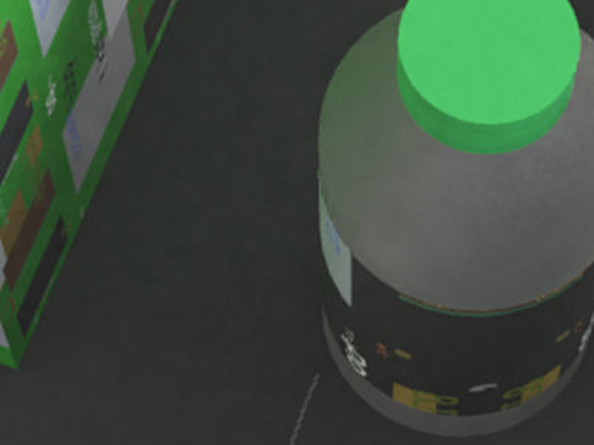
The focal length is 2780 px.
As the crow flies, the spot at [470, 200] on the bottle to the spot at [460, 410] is 0.091 m.
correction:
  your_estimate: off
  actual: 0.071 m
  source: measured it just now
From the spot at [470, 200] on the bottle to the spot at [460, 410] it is 0.071 m.
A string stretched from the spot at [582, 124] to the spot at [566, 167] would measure 0.006 m.
